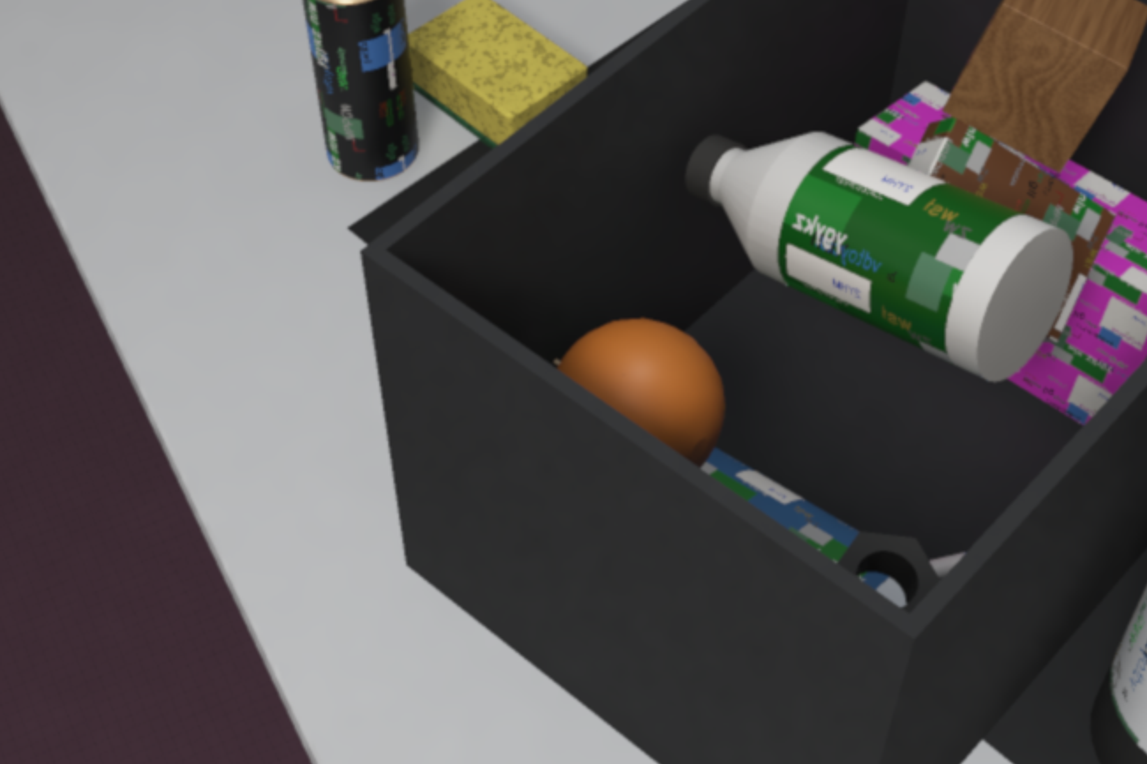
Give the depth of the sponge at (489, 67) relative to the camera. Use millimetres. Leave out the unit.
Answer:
1029
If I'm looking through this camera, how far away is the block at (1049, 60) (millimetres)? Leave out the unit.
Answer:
784
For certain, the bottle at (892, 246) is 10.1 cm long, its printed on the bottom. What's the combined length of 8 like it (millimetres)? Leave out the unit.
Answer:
808
